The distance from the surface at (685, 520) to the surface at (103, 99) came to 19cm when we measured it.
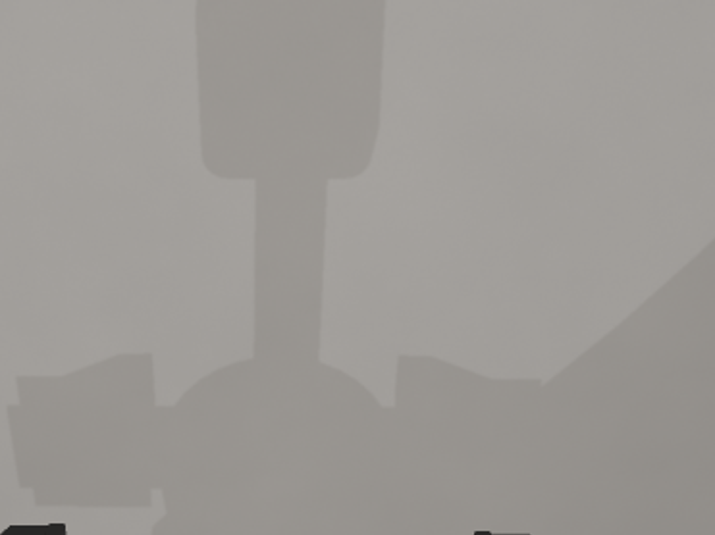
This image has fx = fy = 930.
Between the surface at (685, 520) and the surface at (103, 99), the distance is 19cm.
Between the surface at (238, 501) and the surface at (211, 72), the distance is 11.5cm.
